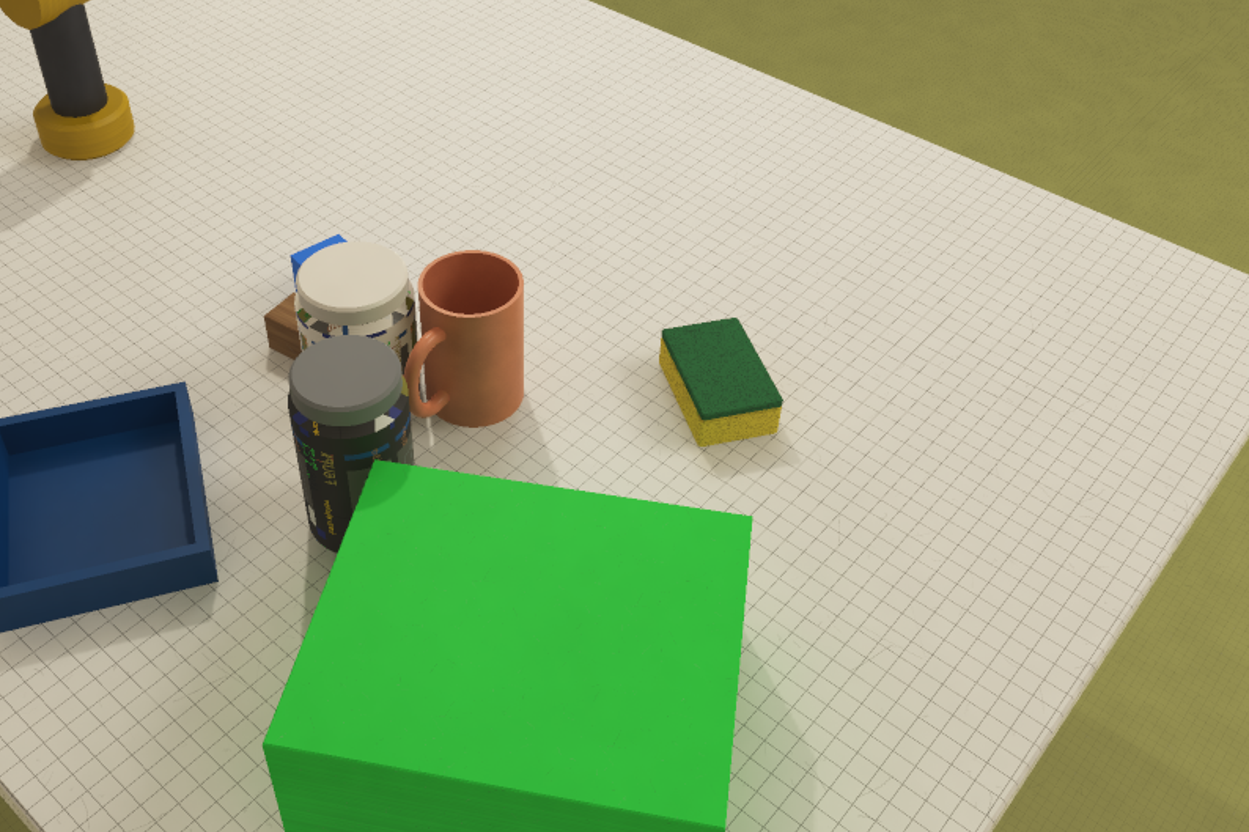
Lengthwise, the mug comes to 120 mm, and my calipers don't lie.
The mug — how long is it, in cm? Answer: 12
